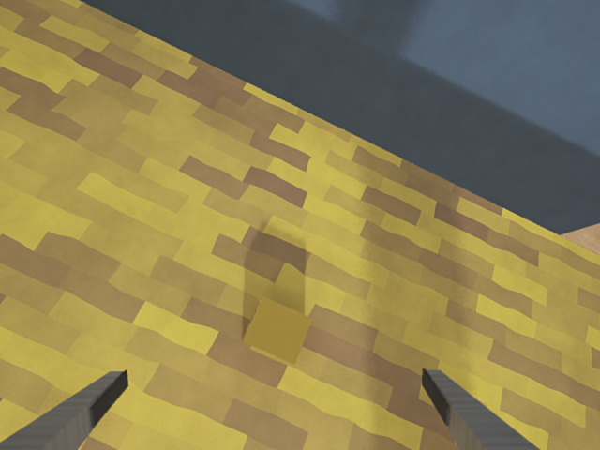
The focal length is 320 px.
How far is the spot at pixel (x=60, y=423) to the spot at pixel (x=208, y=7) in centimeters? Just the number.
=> 73.7
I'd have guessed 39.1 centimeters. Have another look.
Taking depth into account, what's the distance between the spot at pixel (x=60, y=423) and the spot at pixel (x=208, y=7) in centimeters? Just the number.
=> 73.7
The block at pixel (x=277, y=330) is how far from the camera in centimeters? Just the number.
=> 22.7
